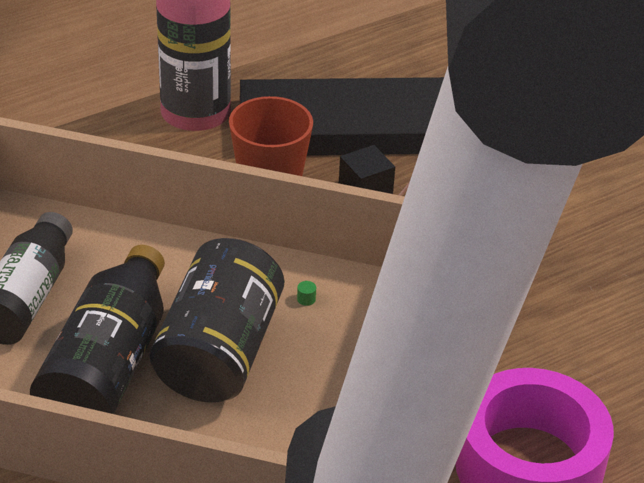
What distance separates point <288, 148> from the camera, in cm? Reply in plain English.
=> 127.2 centimetres or so.
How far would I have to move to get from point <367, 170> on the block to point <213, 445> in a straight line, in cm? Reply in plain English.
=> Roughly 37.2 centimetres.
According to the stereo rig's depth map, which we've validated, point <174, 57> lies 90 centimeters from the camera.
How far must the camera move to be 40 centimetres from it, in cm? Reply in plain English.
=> That would be 50 centimetres.
